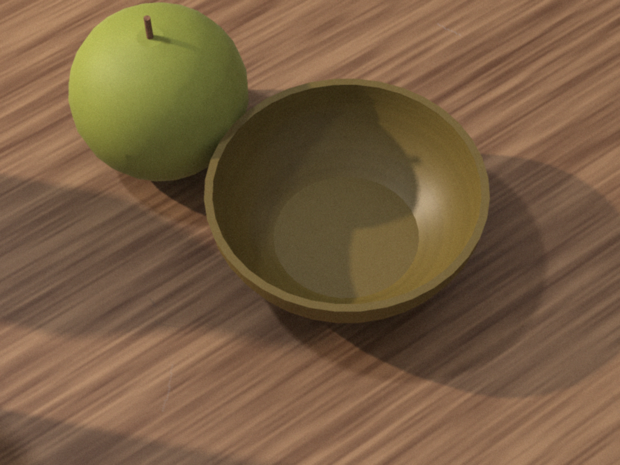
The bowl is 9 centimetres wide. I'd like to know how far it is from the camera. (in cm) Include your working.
Physical span = 9.0 cm (your figure)
Edge pixels: (204, 200), (489, 200)
Span in pixels = 489 − 204 = 285 px
Focal length ≈ 1420 px
Depth = focal length × physical span ÷ span in pixels = 1420 × 9.0 ÷ 285 = 44.8 cm
